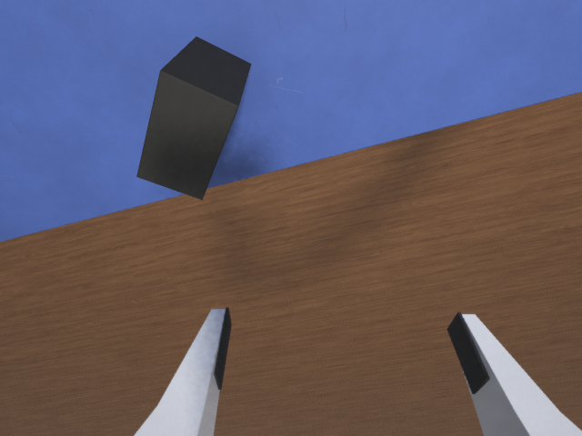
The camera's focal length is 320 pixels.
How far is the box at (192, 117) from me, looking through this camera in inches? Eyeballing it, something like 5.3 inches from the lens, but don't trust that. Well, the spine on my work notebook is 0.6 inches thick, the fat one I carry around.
7.3 inches
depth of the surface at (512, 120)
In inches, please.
43.6 inches
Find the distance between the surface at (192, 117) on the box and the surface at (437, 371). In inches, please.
101.9 inches
